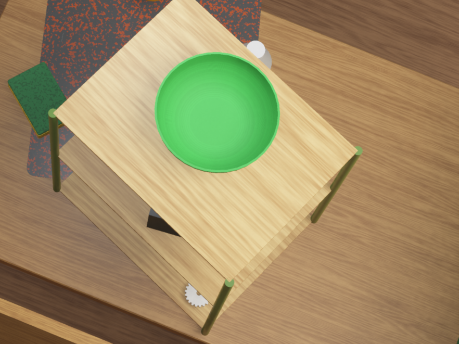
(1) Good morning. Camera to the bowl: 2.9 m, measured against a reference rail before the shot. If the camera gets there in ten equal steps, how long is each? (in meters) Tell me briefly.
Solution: That comes to 0.29 m.
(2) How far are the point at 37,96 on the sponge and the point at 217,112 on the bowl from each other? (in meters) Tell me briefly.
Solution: Straight line: 0.68 m.
